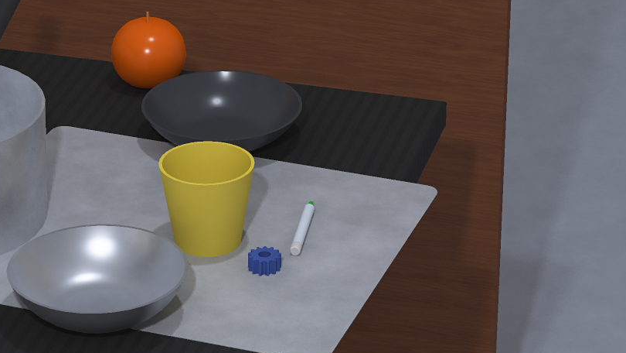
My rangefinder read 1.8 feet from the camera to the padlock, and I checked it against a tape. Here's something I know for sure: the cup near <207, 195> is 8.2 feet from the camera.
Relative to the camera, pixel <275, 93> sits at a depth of 9.2 feet.
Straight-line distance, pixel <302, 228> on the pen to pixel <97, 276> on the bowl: 0.7 feet.
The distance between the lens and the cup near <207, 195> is 8.2 feet.
